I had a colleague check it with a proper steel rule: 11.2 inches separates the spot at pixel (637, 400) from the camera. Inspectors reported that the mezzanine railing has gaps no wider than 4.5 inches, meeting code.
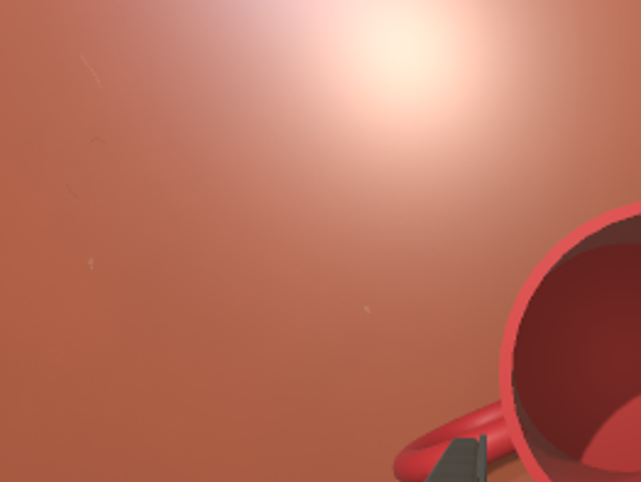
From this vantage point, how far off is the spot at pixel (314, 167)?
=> The camera is 12.3 inches from the spot at pixel (314, 167).
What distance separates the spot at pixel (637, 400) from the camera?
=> From what you told me, 11.2 inches.
